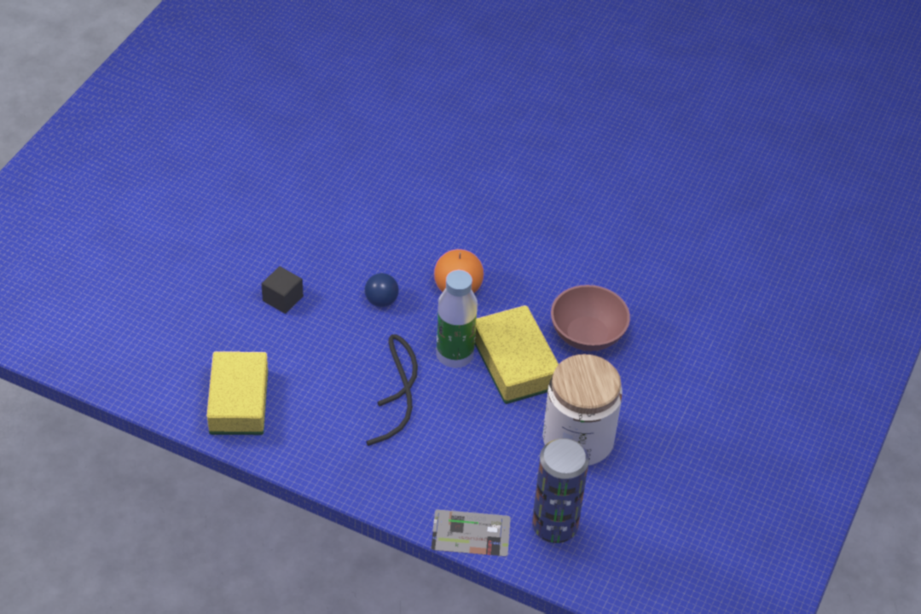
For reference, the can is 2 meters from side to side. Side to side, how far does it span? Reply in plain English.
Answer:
That 2 meters doesn't fit this picture. I'd estimate 0.05 meters.
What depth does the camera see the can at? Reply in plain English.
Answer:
Somewhere near 1.86 meters.
